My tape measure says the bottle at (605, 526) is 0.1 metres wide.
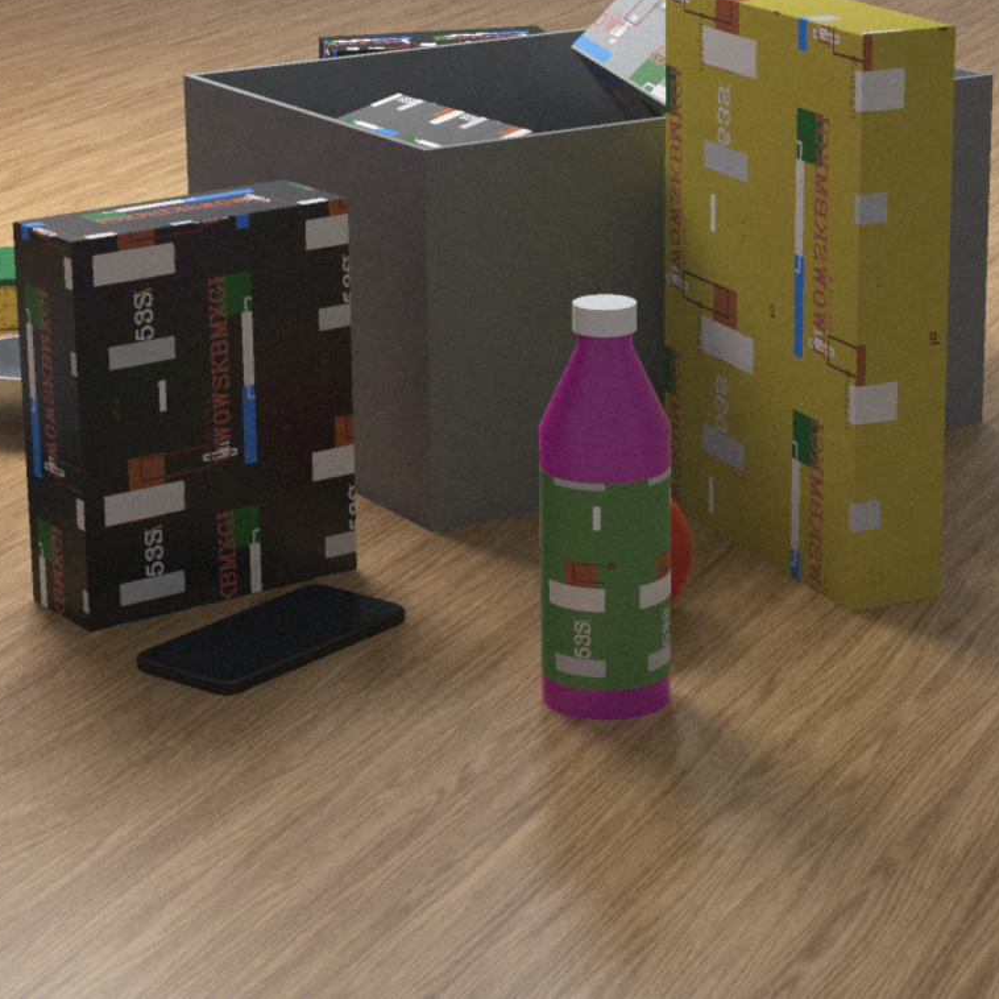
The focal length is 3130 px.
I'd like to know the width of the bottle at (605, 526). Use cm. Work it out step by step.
Physical size ≈ 10.0 cm (from the question)
There's nothing to calculate: the width is 10.0 cm.
